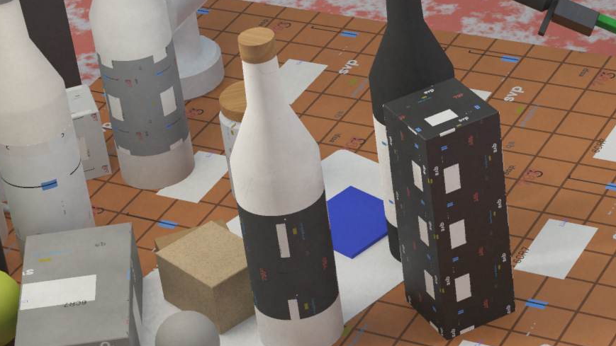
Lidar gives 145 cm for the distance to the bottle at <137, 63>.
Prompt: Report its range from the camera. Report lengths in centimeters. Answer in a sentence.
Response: No need to estimate: it's 145 cm.

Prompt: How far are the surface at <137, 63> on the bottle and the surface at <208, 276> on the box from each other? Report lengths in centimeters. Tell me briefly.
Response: 20 cm

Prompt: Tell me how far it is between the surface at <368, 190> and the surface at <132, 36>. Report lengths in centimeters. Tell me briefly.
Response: Straight line: 21 cm.

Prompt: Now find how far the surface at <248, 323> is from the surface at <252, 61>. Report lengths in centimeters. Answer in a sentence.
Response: It comes to 22 cm.

